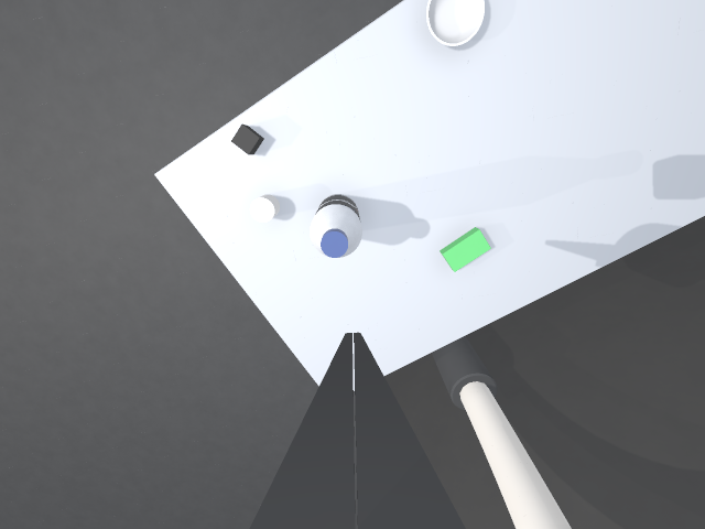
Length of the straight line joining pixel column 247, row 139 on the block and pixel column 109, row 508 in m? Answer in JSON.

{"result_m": 2.245}

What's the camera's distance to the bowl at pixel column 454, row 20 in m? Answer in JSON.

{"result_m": 0.431}

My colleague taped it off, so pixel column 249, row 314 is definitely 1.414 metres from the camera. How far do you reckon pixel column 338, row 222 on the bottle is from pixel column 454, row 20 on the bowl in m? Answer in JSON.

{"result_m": 0.34}

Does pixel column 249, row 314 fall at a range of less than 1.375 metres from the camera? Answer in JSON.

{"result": false}

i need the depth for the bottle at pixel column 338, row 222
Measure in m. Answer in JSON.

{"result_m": 0.389}

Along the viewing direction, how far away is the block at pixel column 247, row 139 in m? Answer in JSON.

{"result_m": 0.475}

